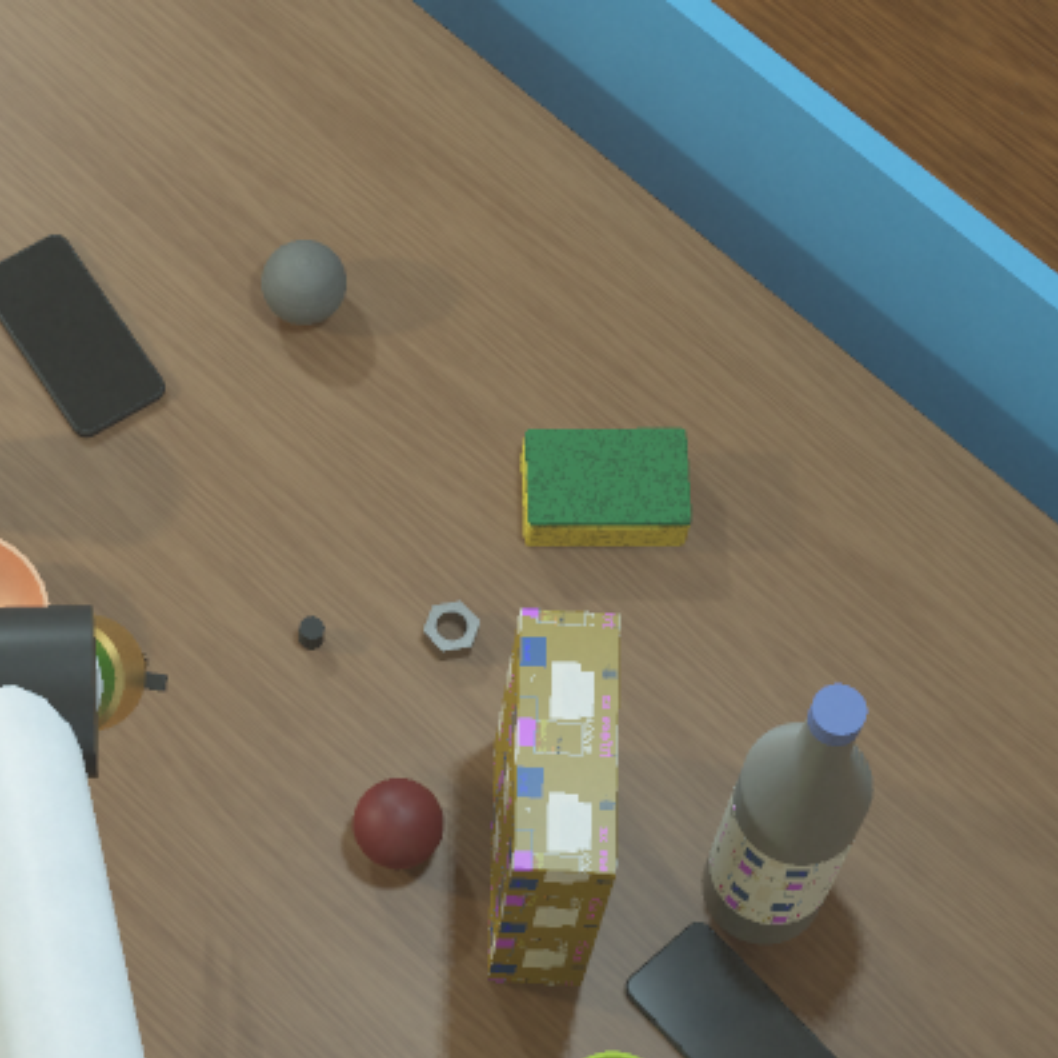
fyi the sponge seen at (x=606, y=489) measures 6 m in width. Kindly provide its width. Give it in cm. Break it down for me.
6 m can't be right, so I'll go by the picture.
Depth ~ 225.6 cm
Edges: (607, 430), (607, 544)
Apparent size = 544 - 430 = 114 px
Focal length ~ 3490 px
Real size = depth * apparent size / focal length = 225.6 * 114 / 3490 = 7.4 cm
